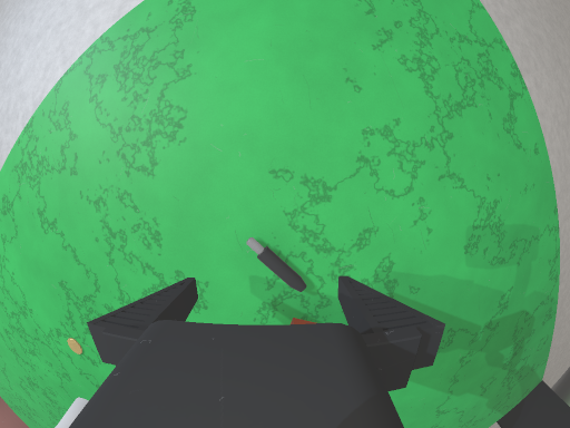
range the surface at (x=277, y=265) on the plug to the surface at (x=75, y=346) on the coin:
9.1 inches
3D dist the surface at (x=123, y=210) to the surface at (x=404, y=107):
7.7 inches
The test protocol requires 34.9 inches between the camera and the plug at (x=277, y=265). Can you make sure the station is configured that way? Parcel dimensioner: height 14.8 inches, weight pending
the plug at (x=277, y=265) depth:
5.8 inches
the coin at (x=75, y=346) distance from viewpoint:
6.6 inches
